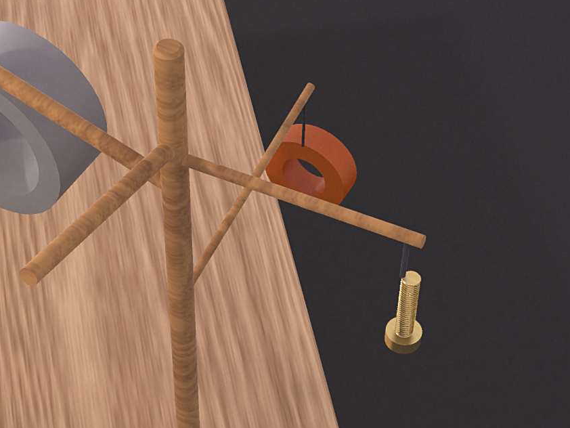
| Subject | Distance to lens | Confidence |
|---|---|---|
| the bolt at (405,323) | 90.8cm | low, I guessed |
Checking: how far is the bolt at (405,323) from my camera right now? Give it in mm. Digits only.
729
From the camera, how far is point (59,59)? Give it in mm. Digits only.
802
